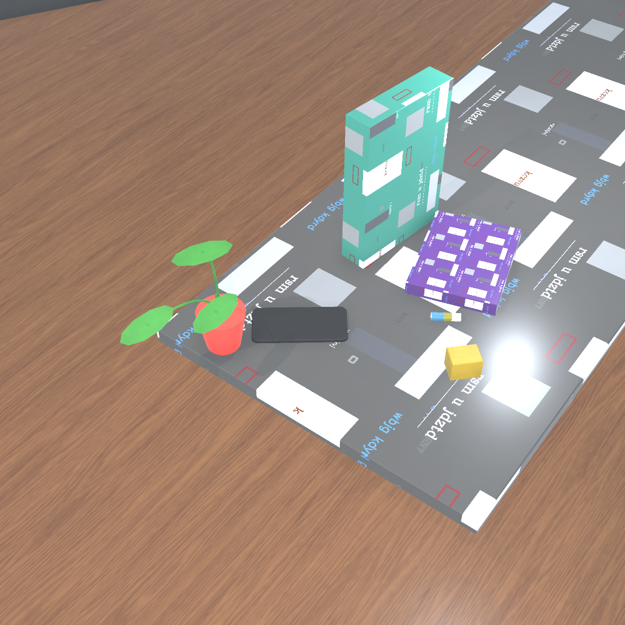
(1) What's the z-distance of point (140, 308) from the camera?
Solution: Approximately 2.63 meters
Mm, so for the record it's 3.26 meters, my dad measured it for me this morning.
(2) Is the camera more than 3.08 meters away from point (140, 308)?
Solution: Yes
